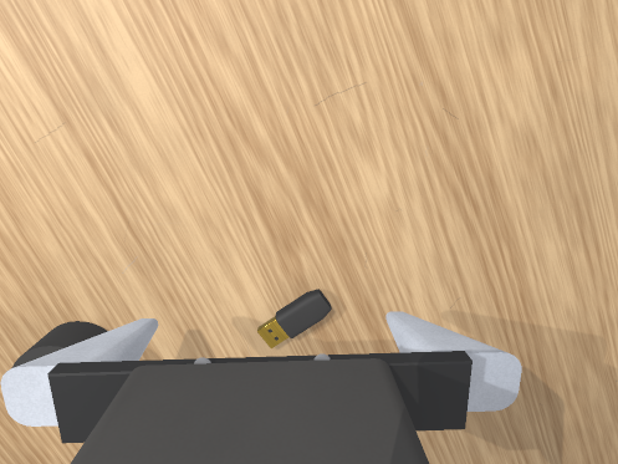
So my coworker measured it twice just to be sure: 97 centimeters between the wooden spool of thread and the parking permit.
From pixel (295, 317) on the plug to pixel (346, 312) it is 2.8 centimeters.
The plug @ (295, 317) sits 17.9 centimeters from the camera.
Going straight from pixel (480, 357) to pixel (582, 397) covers 15.2 centimeters.
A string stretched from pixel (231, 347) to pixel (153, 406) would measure 11.1 centimeters.
